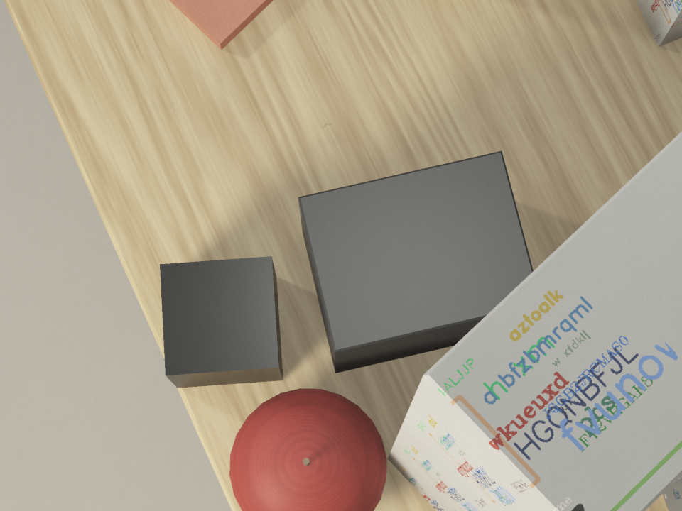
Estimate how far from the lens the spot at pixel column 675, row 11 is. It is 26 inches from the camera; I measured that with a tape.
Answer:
26 inches
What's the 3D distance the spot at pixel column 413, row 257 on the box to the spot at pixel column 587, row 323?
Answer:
9.8 inches
